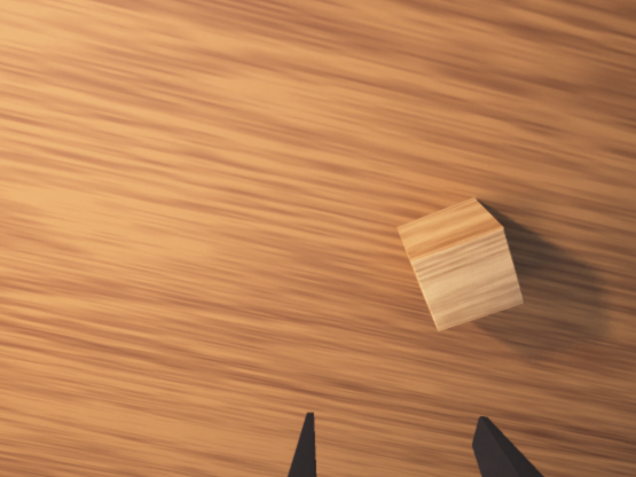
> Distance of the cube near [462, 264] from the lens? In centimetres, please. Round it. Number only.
22
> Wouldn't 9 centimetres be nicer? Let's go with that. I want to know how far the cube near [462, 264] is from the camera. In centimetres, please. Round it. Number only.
22
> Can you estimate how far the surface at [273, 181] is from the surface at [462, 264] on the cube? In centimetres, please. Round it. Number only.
11
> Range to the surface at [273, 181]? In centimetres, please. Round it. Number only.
25
